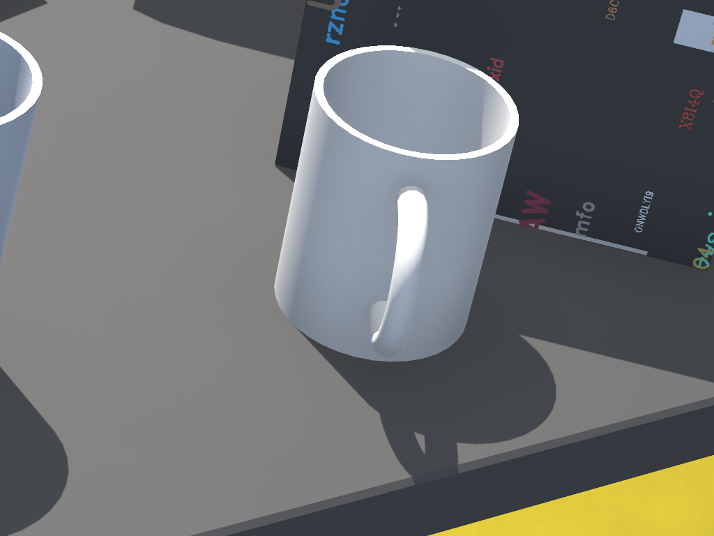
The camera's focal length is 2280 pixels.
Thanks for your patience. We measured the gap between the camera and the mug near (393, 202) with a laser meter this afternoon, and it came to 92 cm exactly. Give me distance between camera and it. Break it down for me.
Distance: about 92.0 cm (given)
No estimate is needed, so the answer is 92.0 cm.
